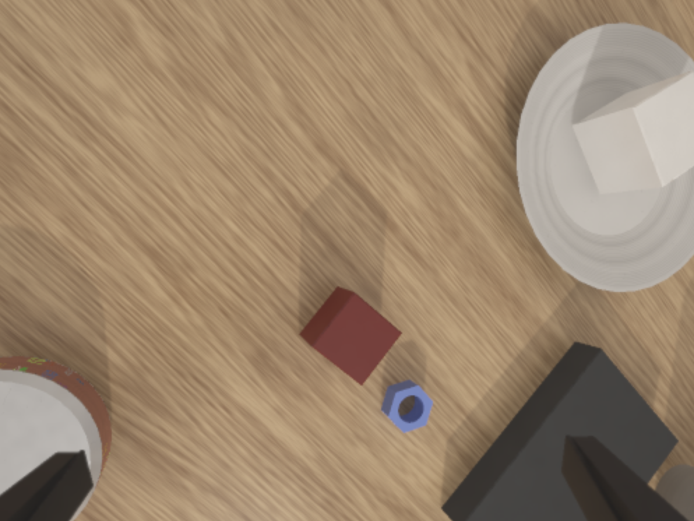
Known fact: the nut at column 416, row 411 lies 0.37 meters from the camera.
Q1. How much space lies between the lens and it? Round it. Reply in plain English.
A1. The distance from the camera to the nut at column 416, row 411 is 0.37 meters.

